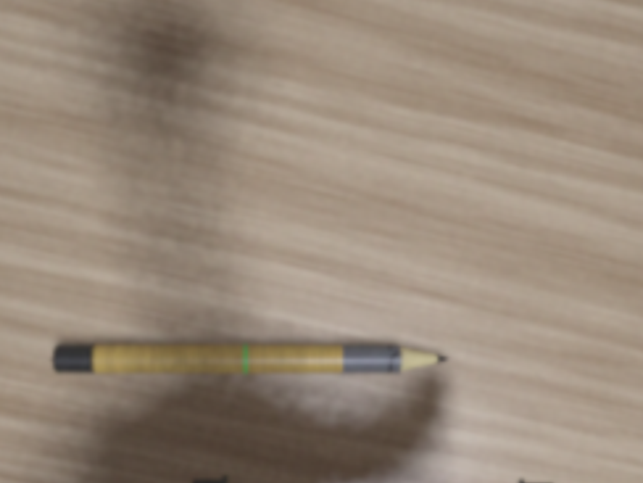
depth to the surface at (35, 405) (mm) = 247
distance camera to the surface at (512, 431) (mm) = 259
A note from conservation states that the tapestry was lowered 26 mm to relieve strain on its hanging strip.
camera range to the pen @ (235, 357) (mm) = 244
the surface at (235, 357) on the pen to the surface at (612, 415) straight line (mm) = 138
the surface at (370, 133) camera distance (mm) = 267
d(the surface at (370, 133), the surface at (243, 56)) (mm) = 51
